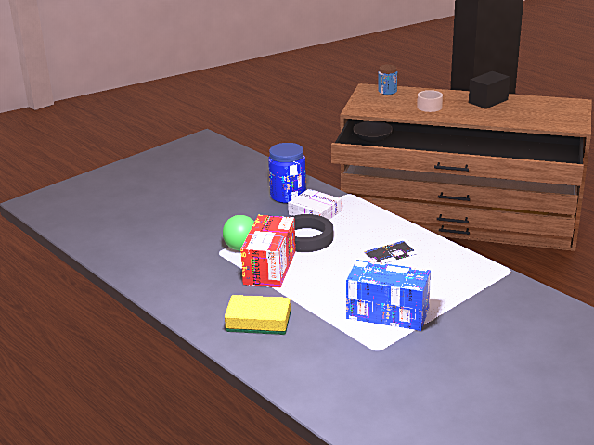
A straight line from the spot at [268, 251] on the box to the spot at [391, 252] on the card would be 0.26 m long.
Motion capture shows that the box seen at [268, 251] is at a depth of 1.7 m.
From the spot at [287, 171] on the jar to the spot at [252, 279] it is 0.33 m.
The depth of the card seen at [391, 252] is 1.83 m.
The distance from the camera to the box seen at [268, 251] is 1.7 m.
